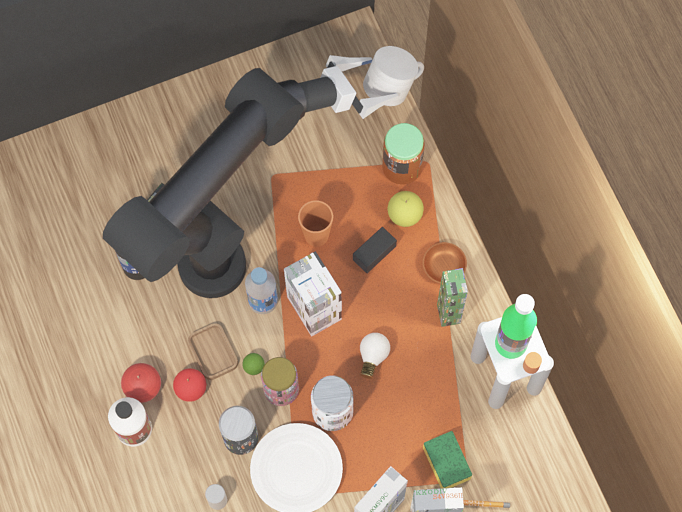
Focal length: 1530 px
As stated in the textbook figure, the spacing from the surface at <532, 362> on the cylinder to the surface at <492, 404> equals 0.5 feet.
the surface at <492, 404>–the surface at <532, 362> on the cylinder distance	0.5 feet.
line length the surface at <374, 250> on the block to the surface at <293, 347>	0.6 feet.
